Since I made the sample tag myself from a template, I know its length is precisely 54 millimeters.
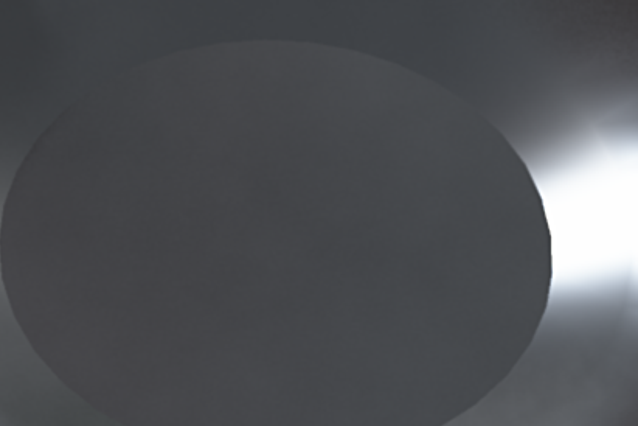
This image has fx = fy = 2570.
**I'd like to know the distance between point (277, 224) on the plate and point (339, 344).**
Around 32 millimeters.

